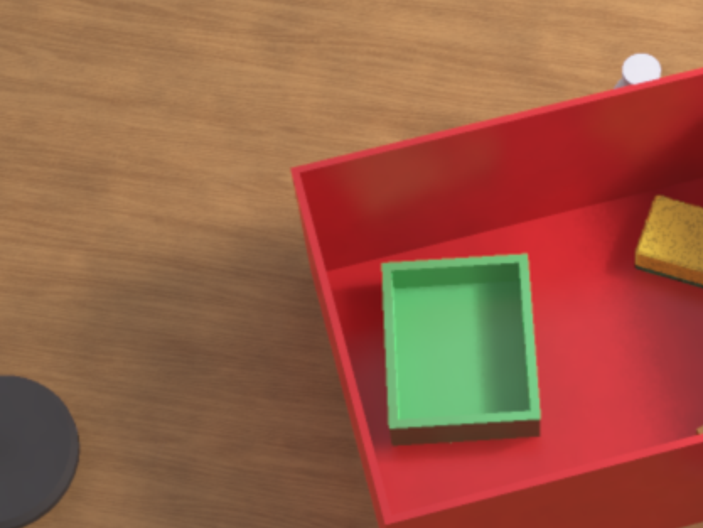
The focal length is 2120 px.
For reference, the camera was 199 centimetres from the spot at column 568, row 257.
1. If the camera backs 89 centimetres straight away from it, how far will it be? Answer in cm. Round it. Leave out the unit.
288
